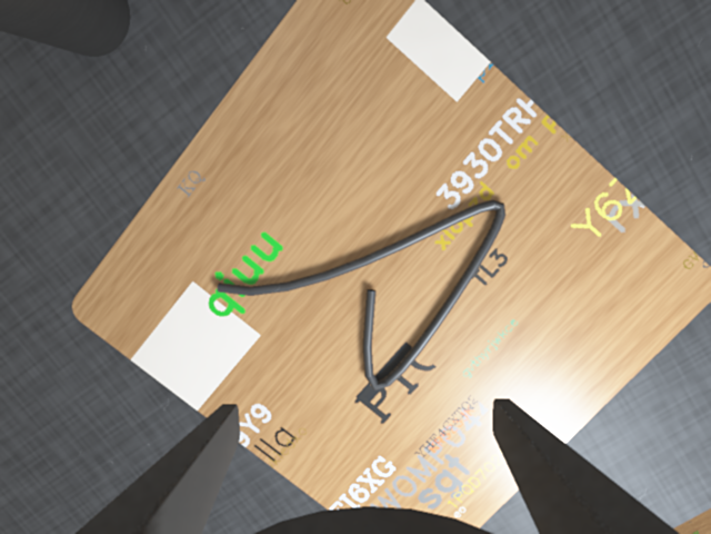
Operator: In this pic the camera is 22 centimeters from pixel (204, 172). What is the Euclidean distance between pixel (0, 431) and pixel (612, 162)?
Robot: 35.5 centimeters
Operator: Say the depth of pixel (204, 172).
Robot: 22 centimeters
